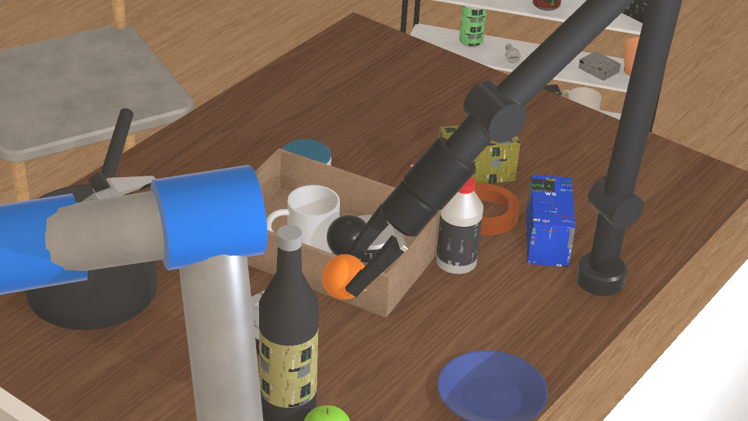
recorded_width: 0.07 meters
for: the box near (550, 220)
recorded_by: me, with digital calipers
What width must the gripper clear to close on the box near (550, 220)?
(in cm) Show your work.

Physical size = 7.0 cm (given)
So the width is 7.0 cm.
